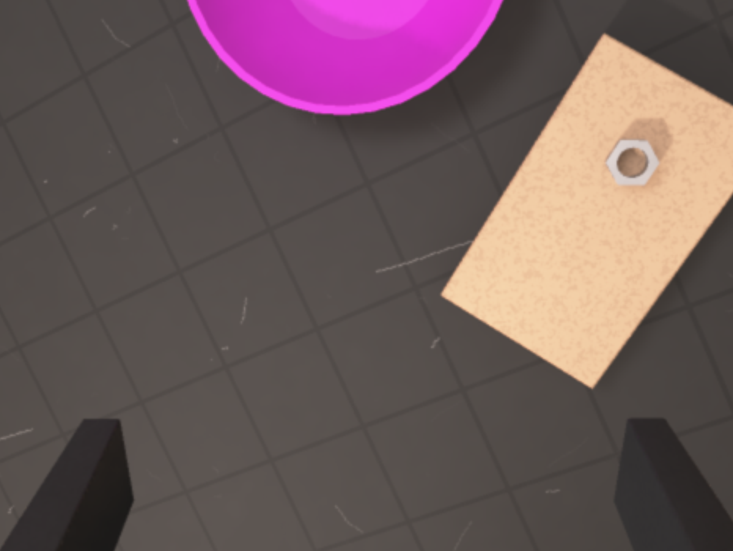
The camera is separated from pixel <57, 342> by 386 millimetres.
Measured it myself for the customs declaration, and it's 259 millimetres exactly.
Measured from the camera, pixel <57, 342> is 259 millimetres away.
